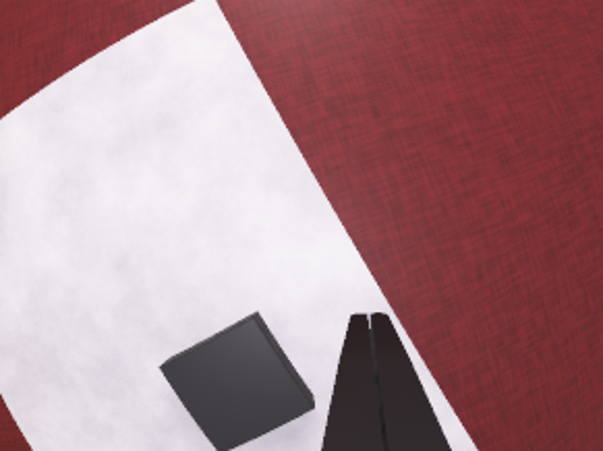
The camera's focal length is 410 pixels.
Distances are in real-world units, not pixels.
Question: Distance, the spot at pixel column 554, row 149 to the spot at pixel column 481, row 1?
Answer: 14.1 cm

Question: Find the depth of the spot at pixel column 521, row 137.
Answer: 27.4 cm

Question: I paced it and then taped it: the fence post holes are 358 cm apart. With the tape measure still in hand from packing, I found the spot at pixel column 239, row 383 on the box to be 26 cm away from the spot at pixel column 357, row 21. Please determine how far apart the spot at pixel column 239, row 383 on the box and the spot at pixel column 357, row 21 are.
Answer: 26 cm

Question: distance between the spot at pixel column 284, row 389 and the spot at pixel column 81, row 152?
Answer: 21.1 cm

